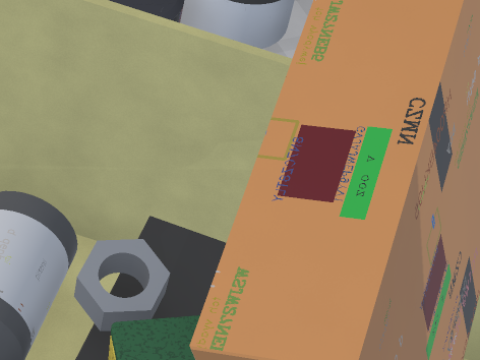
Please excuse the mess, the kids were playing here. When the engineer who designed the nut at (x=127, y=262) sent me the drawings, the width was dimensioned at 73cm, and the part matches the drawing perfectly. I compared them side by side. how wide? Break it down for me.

73cm can't be right, so I'll go by the picture.
Depth ≈ 79.6 cm
Edge pixels: (85, 309), (156, 255)
Apparent span = √((156 - 85)² + (309 - 255)²) = 89 px
Focal length ≈ 1660 px
Physical span = depth × apparent span / focal length = 79.6 × 89 / 1660 = 4.3 cm
